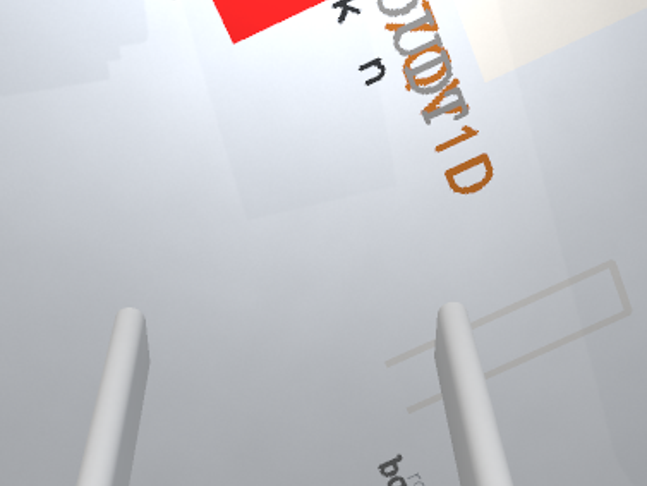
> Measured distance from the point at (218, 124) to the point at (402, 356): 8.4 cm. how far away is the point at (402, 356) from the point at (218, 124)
8.4 cm.
